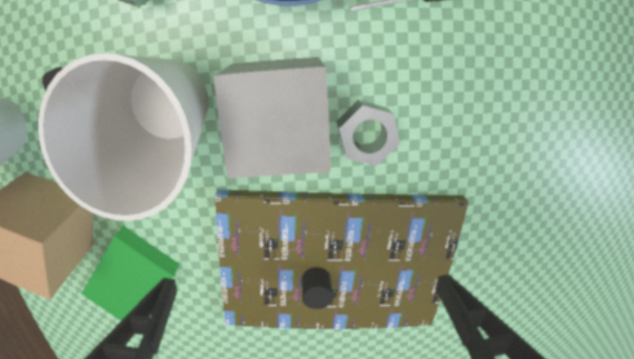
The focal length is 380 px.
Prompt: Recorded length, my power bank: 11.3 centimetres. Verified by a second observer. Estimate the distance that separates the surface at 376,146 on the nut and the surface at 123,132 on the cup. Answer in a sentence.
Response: Going straight from the surface at 376,146 on the nut to the surface at 123,132 on the cup covers 17.9 centimetres.

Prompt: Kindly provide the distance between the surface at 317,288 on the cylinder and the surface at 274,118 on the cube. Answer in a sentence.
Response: The vector from the surface at 317,288 on the cylinder to the surface at 274,118 on the cube has a length of 14.1 centimetres.

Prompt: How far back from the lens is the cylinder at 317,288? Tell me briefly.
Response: The cylinder at 317,288 is at a depth of 27.8 centimetres.

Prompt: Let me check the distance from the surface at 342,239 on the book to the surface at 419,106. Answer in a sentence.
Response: Between the surface at 342,239 on the book and the surface at 419,106, the distance is 11.7 centimetres.

